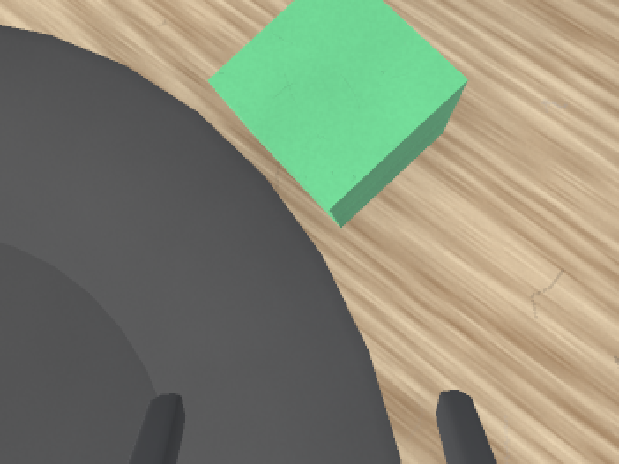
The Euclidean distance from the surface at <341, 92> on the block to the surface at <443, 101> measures 0.7 inches.
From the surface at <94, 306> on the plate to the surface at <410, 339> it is 3 inches.
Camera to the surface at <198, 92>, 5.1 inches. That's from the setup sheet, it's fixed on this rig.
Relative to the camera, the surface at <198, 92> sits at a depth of 5.1 inches.
